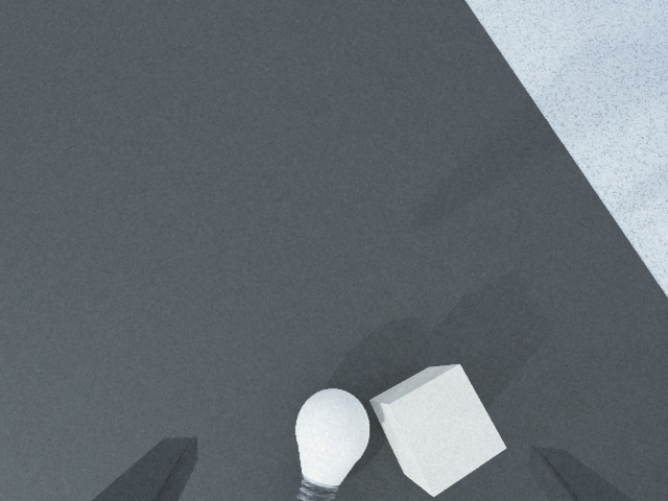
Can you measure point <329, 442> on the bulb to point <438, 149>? ~158 millimeters
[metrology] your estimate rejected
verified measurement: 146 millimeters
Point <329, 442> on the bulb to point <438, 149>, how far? 146 millimeters
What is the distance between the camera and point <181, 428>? ~129 millimeters
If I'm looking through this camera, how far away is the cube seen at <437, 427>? ~114 millimeters
